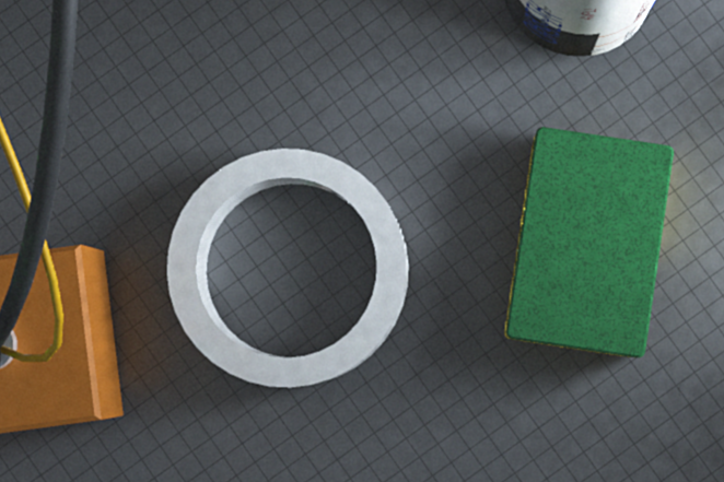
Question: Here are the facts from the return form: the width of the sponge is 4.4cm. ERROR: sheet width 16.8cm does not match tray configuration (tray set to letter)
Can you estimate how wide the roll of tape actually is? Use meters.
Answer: 0.076

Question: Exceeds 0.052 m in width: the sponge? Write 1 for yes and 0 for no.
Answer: 0

